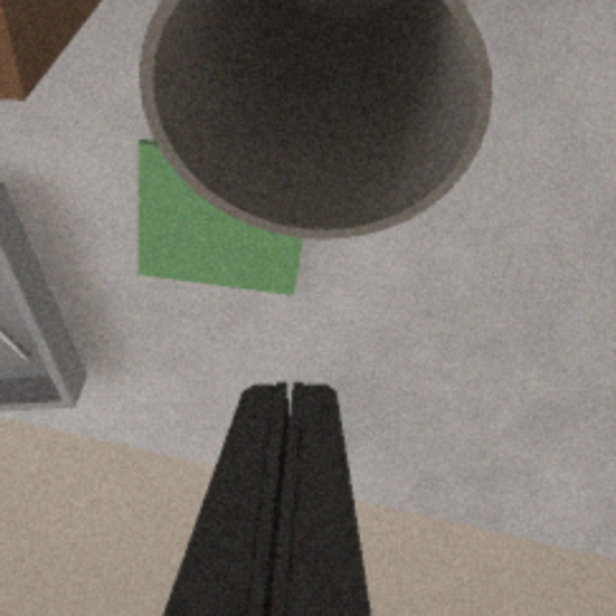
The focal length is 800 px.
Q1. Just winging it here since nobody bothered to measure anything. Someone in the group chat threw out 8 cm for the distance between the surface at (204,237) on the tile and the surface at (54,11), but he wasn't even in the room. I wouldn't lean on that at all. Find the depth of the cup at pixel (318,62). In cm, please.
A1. Somewhere near 24.7 cm.

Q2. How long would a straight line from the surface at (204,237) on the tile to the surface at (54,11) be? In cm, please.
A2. My estimate is 13 cm.

